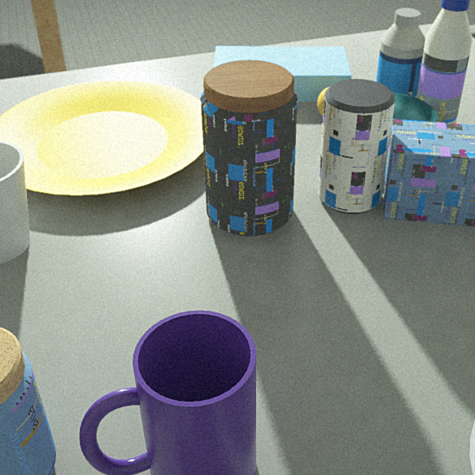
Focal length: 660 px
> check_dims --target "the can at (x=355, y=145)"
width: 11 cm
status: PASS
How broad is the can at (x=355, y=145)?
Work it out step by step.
Actual span: about 11.0 cm, as given
No estimate is needed, so the answer is 11.0 cm.
